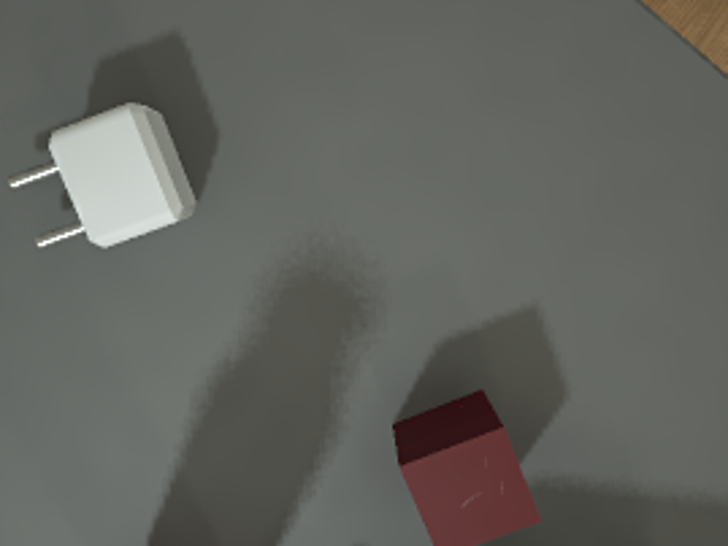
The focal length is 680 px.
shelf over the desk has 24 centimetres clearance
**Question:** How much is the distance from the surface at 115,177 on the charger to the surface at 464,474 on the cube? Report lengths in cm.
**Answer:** 13.3cm

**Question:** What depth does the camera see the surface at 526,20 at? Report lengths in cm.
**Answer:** 20.9cm

